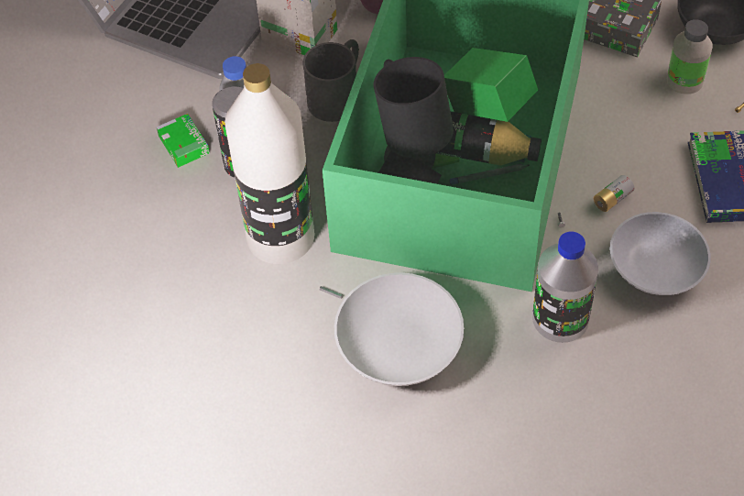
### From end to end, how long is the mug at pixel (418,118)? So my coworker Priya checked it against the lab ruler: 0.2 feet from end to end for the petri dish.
The span of the mug at pixel (418,118) along its longest direction is 0.4 feet.

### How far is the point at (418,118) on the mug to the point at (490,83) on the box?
The direct distance between the point at (418,118) on the mug and the point at (490,83) on the box works out to 0.3 feet.

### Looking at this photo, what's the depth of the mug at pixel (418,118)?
The mug at pixel (418,118) sits 5.2 feet from the camera.

